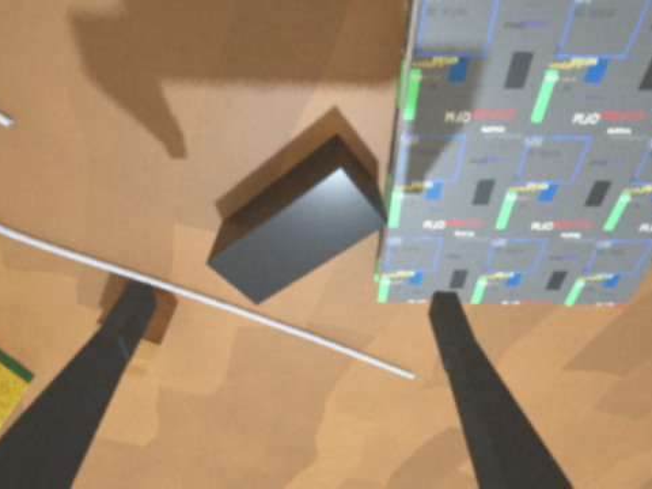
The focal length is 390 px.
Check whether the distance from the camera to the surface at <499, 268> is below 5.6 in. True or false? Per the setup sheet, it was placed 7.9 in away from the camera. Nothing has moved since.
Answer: False
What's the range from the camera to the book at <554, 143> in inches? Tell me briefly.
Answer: 6.4 in from the camera.
